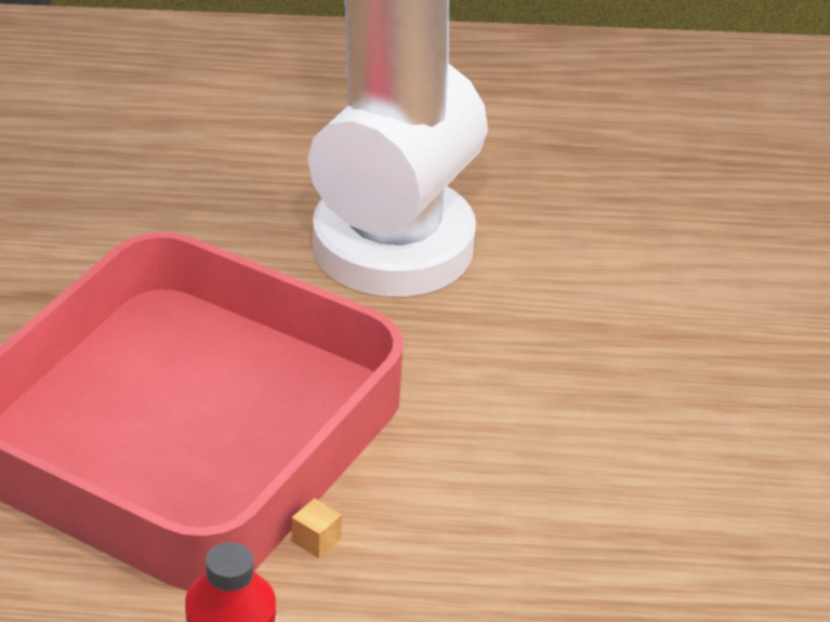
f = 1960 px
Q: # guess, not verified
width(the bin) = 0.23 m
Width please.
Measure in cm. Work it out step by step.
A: Depth ≈ 147.8 cm
Opposite edges: (25, 325), (337, 480)
Size in pixels = √((337 - 25)² + (480 - 325)²) = 348 px
Physical size = depth × size in pixels / focal length = 147.8 × 348 / 1960 = 26.2 cm
